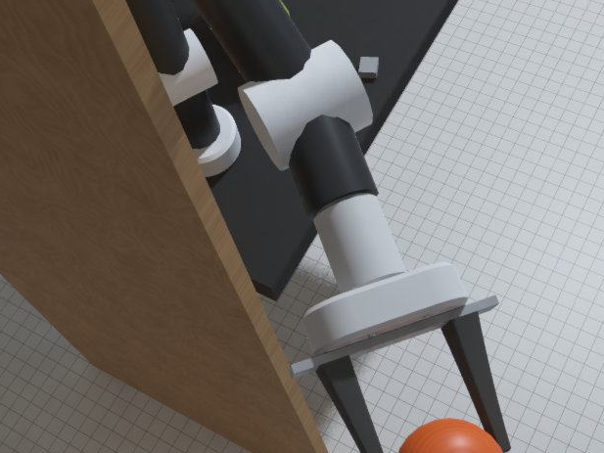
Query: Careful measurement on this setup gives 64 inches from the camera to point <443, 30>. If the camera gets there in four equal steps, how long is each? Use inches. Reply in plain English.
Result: It works out to 16 inches.
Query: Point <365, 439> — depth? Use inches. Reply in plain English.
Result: The z-distance from the camera to point <365, 439> is 15.5 inches.
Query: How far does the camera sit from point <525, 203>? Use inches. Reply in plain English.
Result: Seen from the camera, point <525, 203> lies at a depth of 56.5 inches.
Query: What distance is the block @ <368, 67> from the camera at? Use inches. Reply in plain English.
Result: Along the camera's viewing axis, the block @ <368, 67> is 31.5 inches out.
